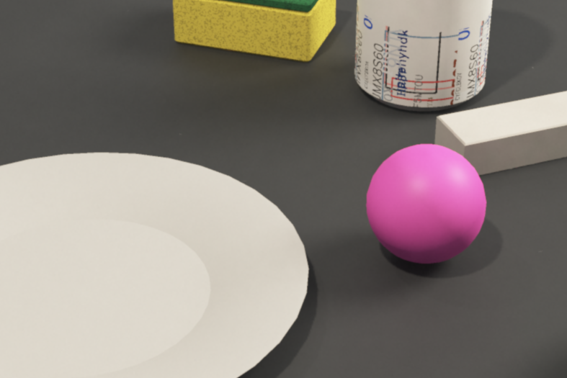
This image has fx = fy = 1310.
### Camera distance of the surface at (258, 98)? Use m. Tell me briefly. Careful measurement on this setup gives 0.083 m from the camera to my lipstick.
The surface at (258, 98) sits 0.767 m from the camera.

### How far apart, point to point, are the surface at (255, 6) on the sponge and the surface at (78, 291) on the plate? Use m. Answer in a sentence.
The segment joining the surface at (255, 6) on the sponge and the surface at (78, 291) on the plate has a length of 0.262 m.

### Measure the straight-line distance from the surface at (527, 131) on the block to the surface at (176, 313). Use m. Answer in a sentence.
The direct distance between the surface at (527, 131) on the block and the surface at (176, 313) works out to 0.223 m.

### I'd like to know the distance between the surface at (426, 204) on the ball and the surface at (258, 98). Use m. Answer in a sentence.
The vector from the surface at (426, 204) on the ball to the surface at (258, 98) has a length of 0.202 m.

